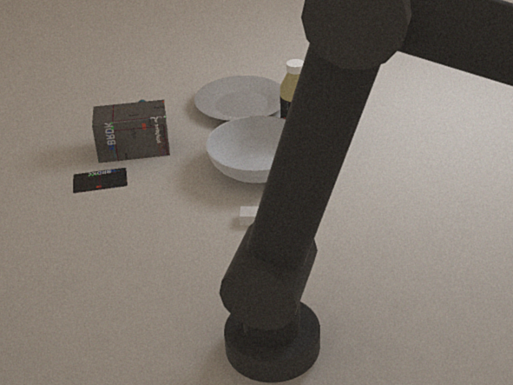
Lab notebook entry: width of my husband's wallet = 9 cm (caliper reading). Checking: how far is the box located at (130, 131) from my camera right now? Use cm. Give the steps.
Physical size ≈ 12.0 cm
Edges: (93, 135), (167, 127)
Apparent size = sqrt((167 - 93)^2 + (135 - 127)^2) = 74 px
Focal length ≈ 760 px
Depth = focal length * physical size / apparent size = 760 * 12.0 / 74 = 123.2 cm
